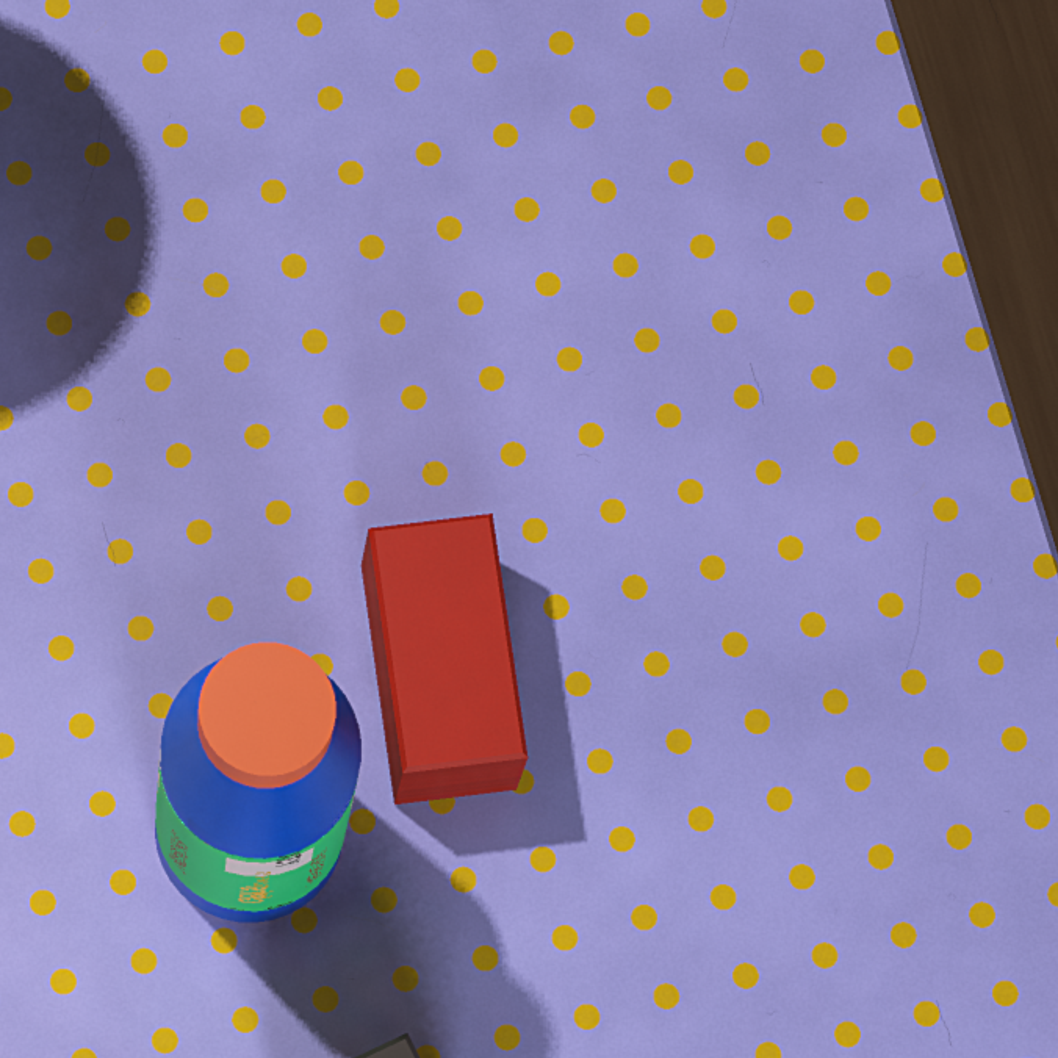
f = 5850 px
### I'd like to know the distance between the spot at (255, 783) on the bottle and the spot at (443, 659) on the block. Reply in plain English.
Straight-line distance, the spot at (255, 783) on the bottle to the spot at (443, 659) on the block: 11 centimetres.

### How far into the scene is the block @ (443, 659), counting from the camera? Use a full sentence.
Along the camera's viewing axis, the block @ (443, 659) is 138 centimetres out.

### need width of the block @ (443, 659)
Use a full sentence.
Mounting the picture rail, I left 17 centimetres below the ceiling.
Measured across, the block @ (443, 659) comes to 3 centimetres.

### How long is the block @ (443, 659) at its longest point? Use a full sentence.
Along its longest axis, the block @ (443, 659) measures 7 centimetres.

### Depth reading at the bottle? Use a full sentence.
The distance from the camera to the bottle is 128 centimetres.

